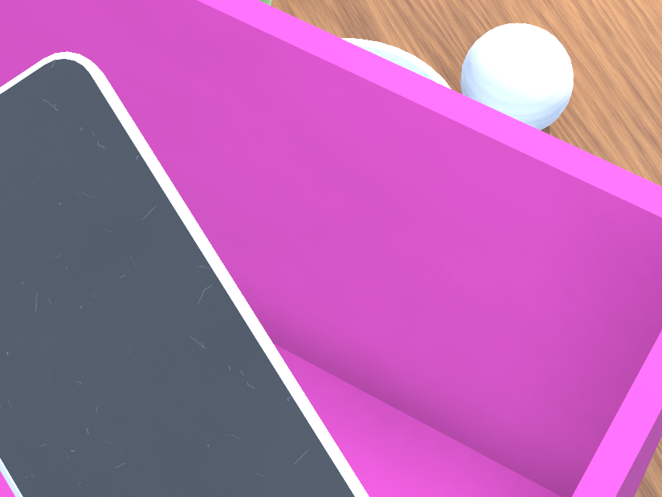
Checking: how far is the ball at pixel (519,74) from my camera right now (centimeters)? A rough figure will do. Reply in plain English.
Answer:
Close to 52 cm.
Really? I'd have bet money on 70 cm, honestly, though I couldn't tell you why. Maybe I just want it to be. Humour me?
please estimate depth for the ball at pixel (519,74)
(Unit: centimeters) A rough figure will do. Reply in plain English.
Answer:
Its depth is about 52 cm.
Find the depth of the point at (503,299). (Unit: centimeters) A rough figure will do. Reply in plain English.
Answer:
It's 40 cm away.
